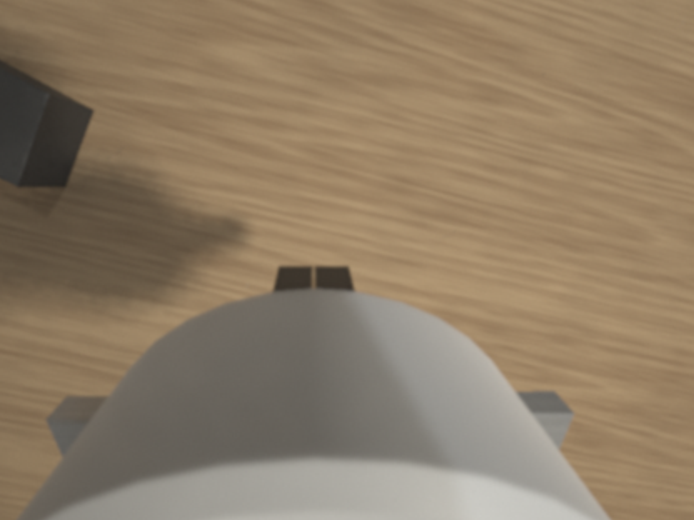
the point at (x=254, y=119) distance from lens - 17.4 cm.
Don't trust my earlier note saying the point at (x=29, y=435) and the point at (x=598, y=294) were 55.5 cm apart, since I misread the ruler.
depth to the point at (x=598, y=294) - 21.7 cm.
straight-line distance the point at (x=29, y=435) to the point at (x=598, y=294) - 37.8 cm.
